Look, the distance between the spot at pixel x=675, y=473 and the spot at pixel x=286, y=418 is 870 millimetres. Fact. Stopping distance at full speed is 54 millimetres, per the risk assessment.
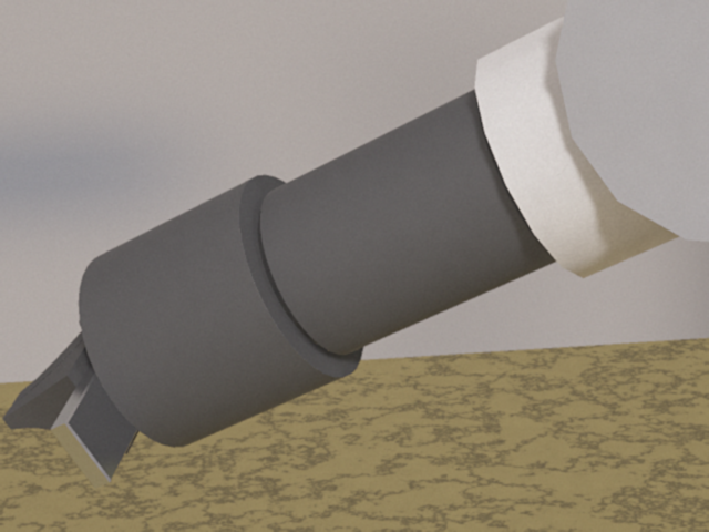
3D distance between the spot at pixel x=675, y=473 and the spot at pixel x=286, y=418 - 870 millimetres
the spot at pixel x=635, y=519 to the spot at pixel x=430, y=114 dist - 2542 millimetres
